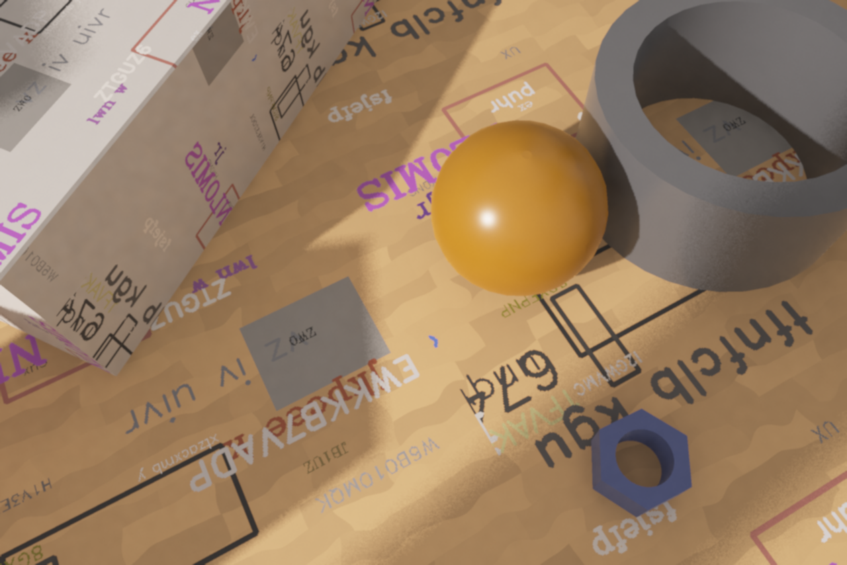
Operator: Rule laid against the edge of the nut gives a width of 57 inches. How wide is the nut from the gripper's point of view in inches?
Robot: It looks closer to 1.2 inches, so I'd double-check that 57 inches.
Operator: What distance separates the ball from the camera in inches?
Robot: Approximately 7.7 inches.
